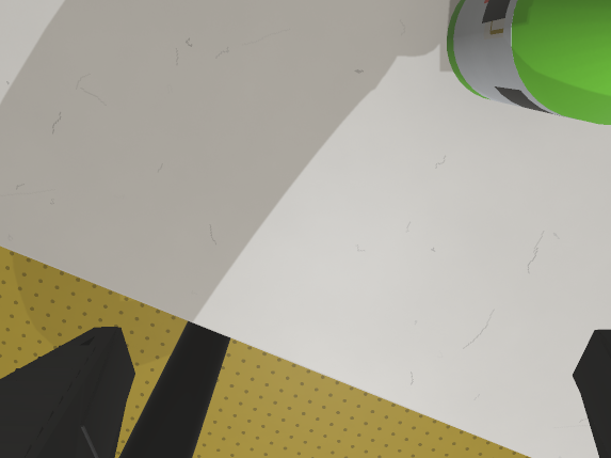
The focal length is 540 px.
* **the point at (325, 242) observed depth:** 12 inches
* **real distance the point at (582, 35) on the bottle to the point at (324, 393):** 43 inches
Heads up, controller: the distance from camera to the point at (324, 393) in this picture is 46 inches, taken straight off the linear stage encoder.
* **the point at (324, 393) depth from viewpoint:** 46 inches
